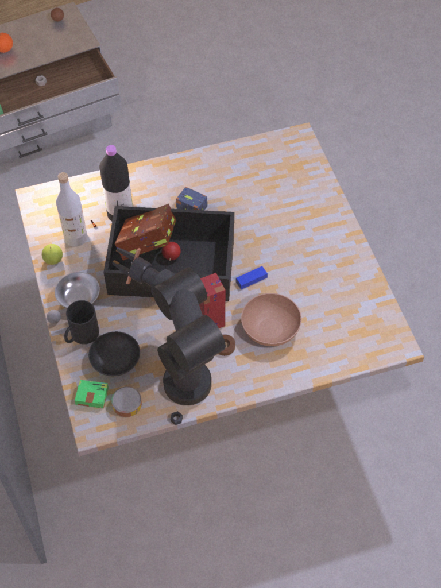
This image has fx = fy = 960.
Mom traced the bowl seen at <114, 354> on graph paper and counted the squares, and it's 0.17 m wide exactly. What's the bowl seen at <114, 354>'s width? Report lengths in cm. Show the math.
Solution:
Actual span = 17.0 cm (your figure)
Answer: 17.0 cm
